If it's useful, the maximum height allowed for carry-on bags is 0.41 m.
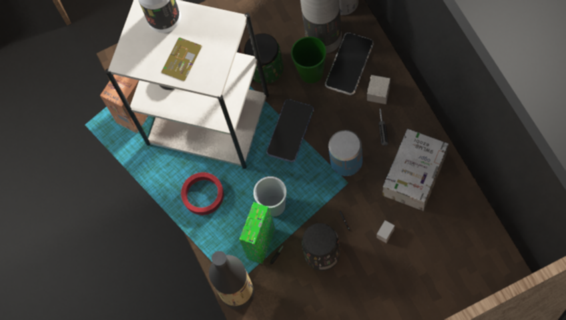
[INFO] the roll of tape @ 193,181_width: 0.1 m.
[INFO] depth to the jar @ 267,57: 2.49 m.
